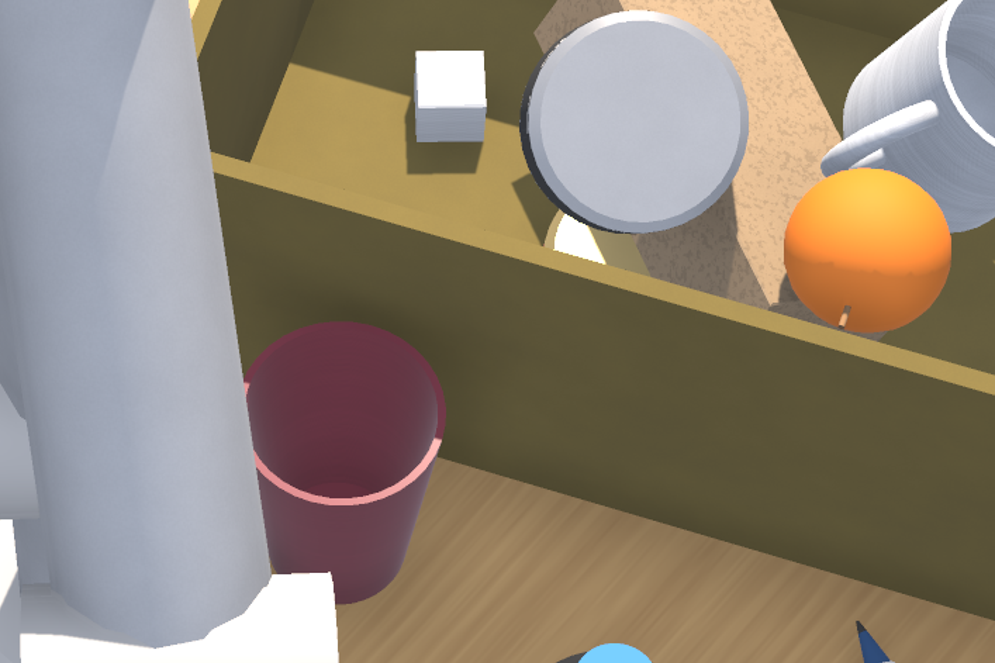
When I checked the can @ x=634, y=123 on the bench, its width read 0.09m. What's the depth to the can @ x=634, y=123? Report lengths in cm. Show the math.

Physical size = 9.0 cm (from the question)
Edge pixels: (520, 121), (748, 121)
Apparent size = 748 - 520 = 228 px
Focal length ≈ 4430 px
Depth = focal length × physical size / apparent size = 4430 × 9.0 / 228 = 174.9 cm
